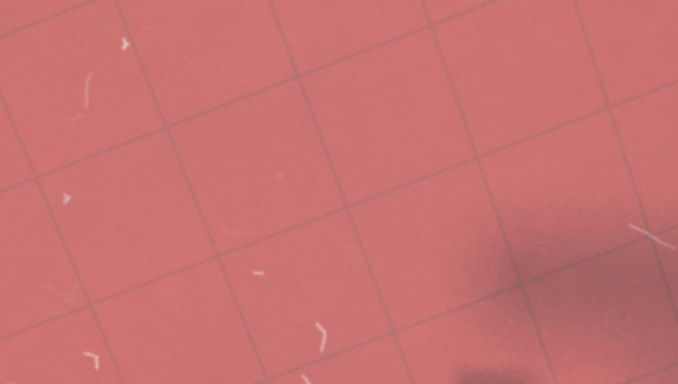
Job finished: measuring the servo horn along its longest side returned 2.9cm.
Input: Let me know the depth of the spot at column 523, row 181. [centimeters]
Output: Estimated at 23.4cm.
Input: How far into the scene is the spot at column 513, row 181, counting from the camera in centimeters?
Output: Close to 23.4cm.
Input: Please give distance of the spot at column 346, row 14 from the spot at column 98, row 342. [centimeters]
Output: approx 10.2cm
